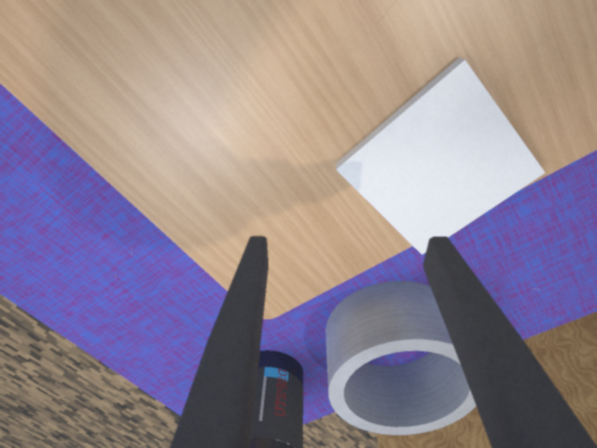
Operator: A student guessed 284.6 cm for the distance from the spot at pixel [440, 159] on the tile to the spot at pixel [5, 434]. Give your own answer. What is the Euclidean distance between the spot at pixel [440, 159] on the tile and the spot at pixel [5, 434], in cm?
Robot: 216 cm
